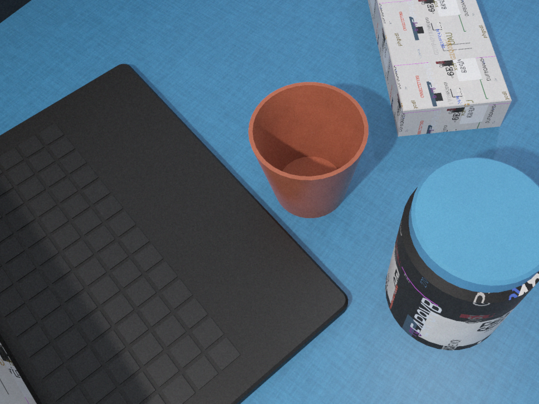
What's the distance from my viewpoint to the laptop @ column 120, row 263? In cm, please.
43.6 centimeters.

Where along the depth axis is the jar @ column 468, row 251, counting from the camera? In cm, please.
31.1 centimeters.

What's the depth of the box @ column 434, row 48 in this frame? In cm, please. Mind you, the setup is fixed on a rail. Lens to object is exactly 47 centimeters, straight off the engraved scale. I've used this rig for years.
47 centimeters.

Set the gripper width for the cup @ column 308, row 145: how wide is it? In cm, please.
7.7 centimeters.

